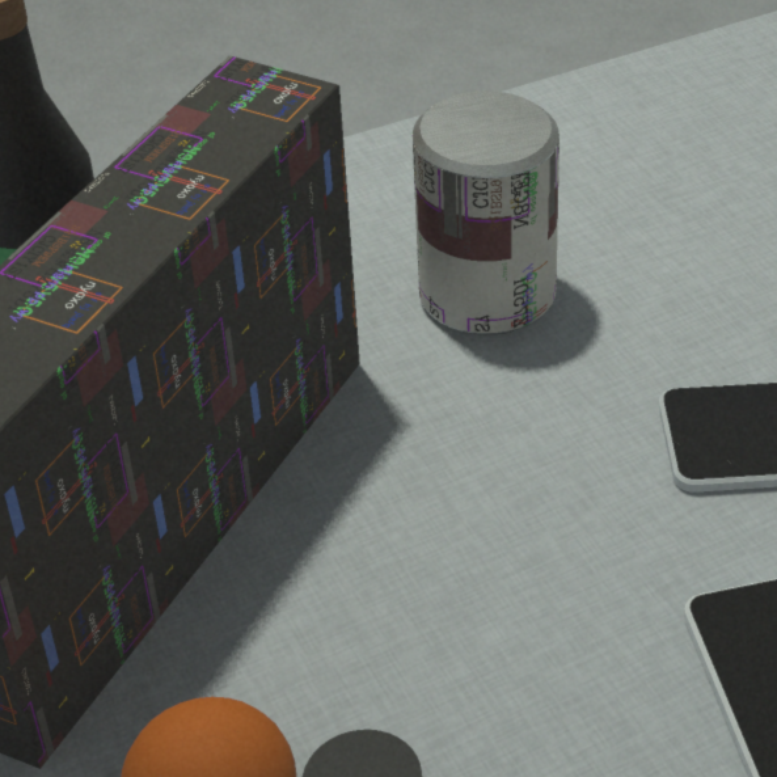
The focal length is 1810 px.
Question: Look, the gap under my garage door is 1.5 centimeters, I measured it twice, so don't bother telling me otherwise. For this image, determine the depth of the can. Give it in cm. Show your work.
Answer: Physical span ≈ 7.2 cm
Endpoints: (416, 212), (557, 212)
Span in pixels = 557 - 416 = 141 px
Depth = focal length · physical span / span in pixels = 1810 · 7.2 / 141 = 92.4 cm
